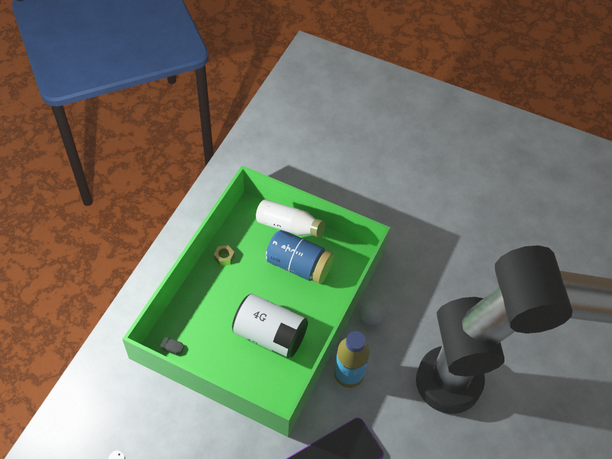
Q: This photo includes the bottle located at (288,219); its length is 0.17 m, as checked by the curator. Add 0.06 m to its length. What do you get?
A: 0.23 m
